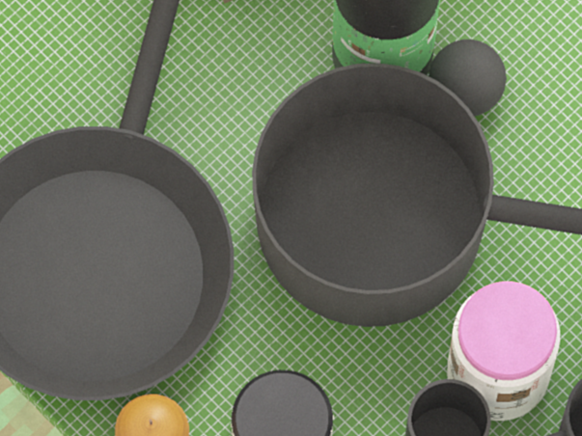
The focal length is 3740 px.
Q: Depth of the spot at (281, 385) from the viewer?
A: about 312 centimeters
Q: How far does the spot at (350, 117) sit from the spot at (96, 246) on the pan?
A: about 25 centimeters
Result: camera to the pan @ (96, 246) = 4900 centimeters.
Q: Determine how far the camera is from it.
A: I think there's been a mix-up: it looks like 319 centimeters, not 4900 centimeters.
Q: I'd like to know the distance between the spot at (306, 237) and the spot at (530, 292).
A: about 24 centimeters
